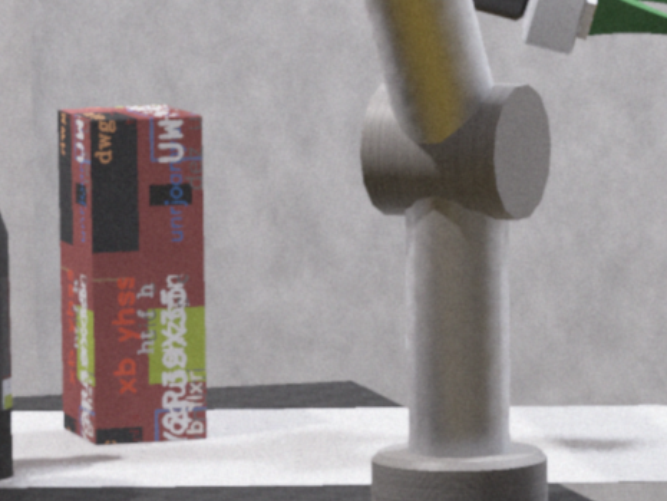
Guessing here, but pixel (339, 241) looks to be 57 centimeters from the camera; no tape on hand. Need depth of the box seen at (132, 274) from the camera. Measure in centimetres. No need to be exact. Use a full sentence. The scene depth at the box seen at (132, 274) is 344 centimeters.
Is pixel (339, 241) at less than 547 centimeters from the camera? No
